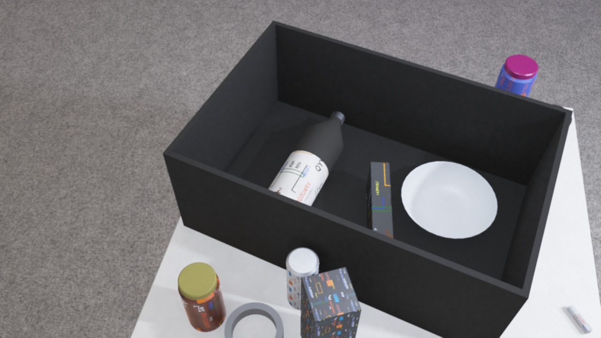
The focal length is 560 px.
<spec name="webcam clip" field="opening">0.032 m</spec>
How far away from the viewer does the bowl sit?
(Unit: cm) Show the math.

Real span ≈ 18.4 cm
Edges: (403, 182), (494, 218)
Span in the image = √((494 − 403)² + (218 − 182)²) = 98 px
Depth = focal length × real span / span in the image = 560 × 18.4 / 98 = 105.1 cm
